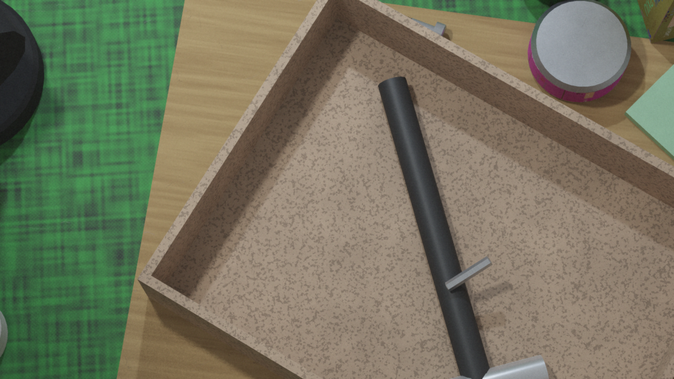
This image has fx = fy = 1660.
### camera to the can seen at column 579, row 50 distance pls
1.4 meters

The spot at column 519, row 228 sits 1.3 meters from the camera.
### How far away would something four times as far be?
5.2 meters

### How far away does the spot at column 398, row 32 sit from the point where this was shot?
1.29 meters

